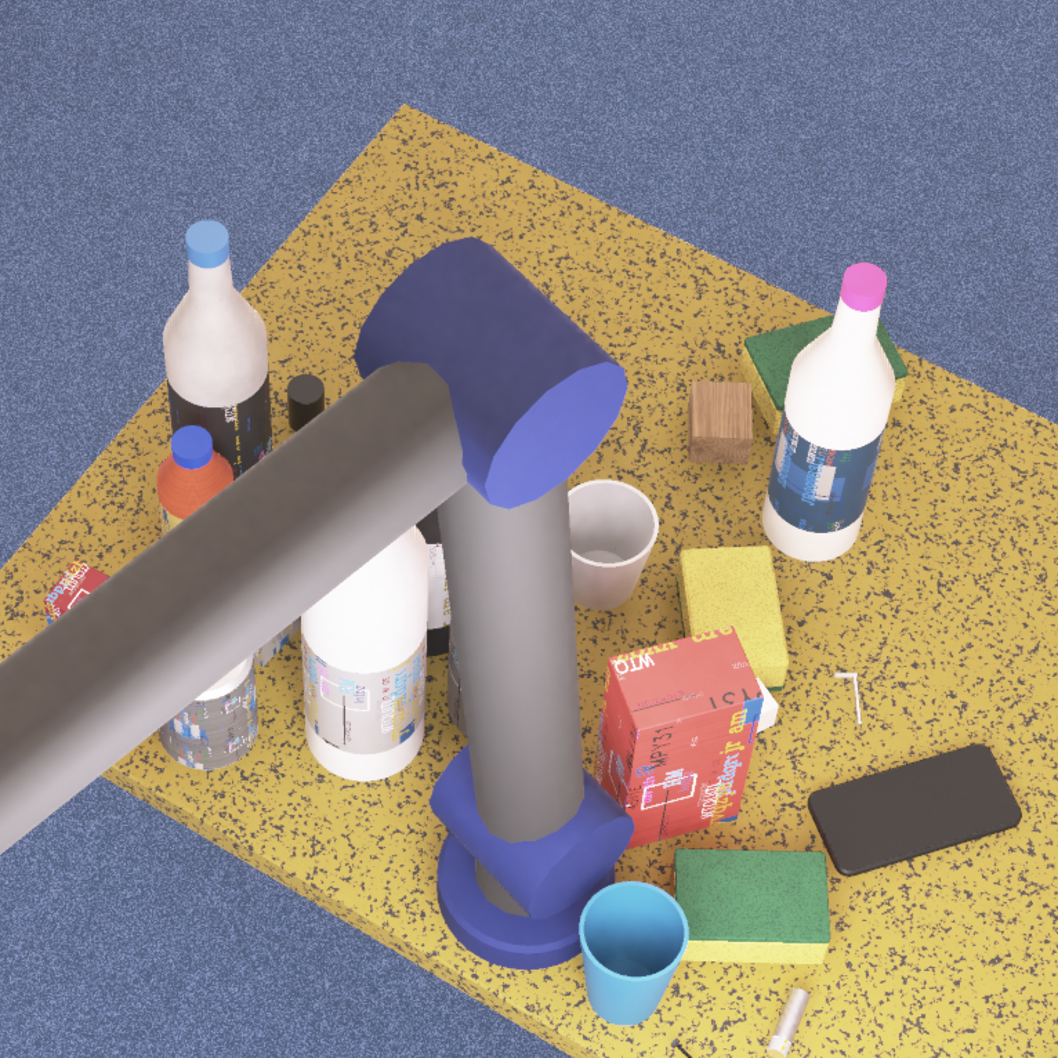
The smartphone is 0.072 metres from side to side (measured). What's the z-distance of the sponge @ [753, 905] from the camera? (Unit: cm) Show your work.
Real size ≈ 10.4 cm
Endpoints: (679, 904), (828, 908)
Size in the image = √((828 − 679)² + (908 − 904)²) = 149 px
Focal length ≈ 2870 px
Depth = focal length × real size / size in the image = 2870 × 10.4 / 149 = 200.3 cm
